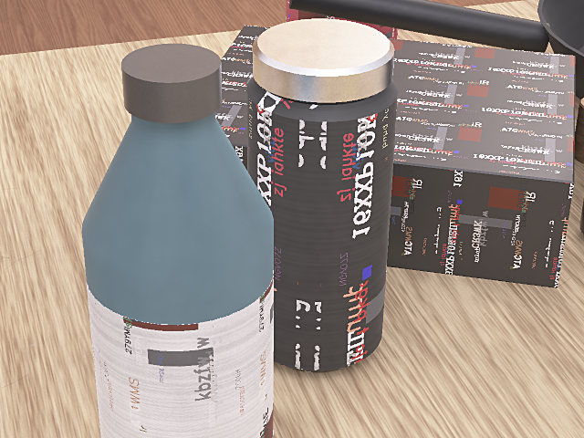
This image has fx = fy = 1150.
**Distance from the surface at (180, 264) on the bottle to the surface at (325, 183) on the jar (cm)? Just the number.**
12.3

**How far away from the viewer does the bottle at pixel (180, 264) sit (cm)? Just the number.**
34.8

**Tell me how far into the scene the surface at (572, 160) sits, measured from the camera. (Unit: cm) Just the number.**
56.1

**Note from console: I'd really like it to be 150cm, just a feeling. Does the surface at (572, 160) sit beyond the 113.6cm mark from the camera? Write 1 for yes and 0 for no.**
0

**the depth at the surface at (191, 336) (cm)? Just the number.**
36.1

